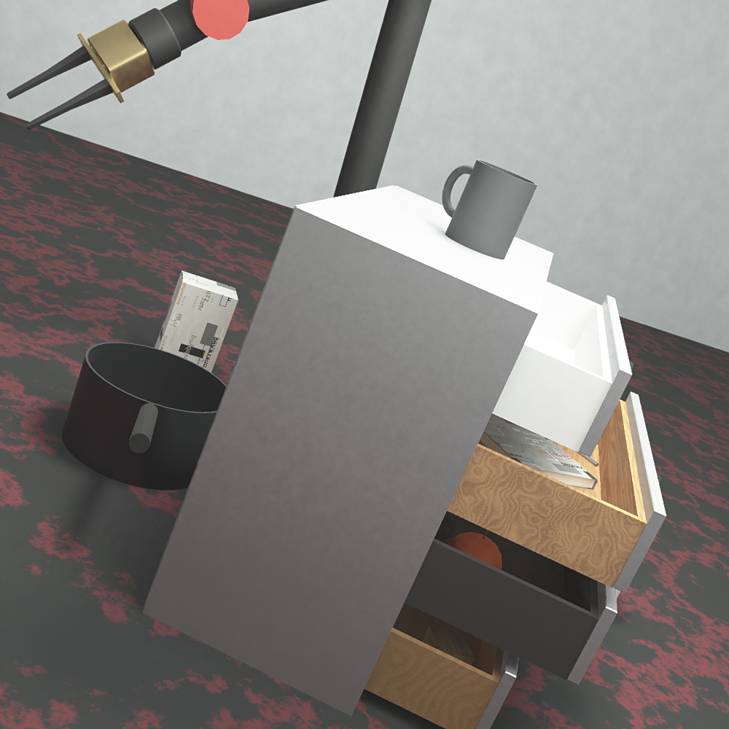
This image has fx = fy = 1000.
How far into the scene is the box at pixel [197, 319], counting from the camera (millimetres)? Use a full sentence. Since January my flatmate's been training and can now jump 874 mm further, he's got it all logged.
The camera depth at the box at pixel [197, 319] is 1626 mm.
